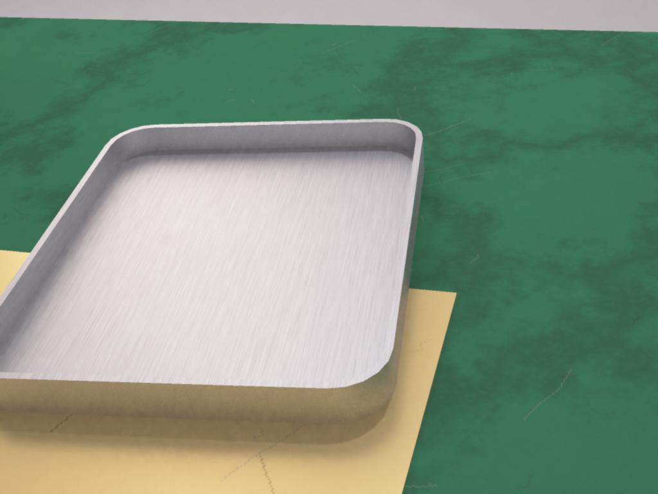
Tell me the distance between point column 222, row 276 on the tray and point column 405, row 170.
About 86 millimeters.

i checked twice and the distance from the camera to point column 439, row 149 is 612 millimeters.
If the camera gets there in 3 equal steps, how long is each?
204 millimeters.

